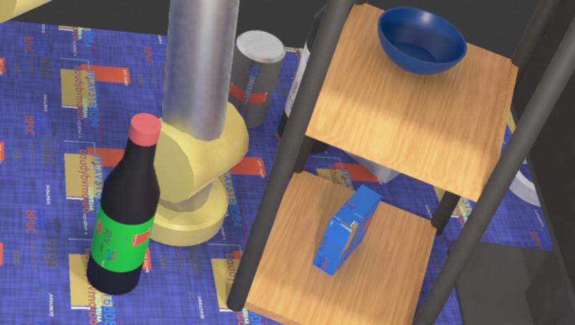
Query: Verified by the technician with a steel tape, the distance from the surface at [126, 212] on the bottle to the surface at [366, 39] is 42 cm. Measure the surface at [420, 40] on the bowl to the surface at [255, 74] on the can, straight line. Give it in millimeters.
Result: 362 mm
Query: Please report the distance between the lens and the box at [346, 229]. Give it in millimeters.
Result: 1592 mm
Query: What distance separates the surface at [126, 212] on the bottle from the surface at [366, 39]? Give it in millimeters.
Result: 420 mm
